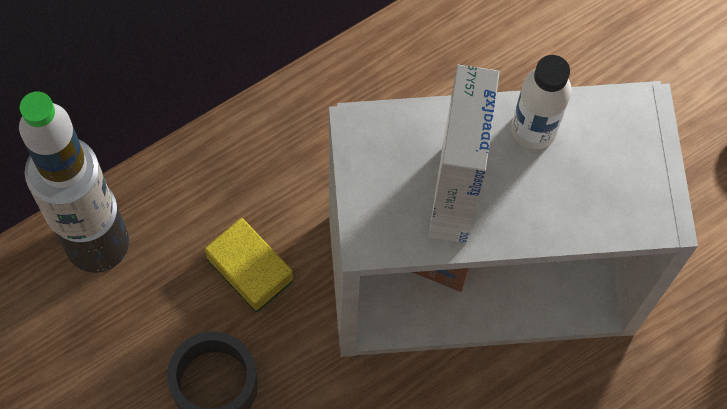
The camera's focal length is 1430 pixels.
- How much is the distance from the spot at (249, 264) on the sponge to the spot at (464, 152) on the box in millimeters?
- approximately 480 millimeters
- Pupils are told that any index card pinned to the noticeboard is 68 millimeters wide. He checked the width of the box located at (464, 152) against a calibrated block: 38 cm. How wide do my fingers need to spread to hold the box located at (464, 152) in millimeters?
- It looks closer to 38 millimeters, so I'd double-check that 38 cm.
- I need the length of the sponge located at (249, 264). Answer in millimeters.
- approximately 93 millimeters
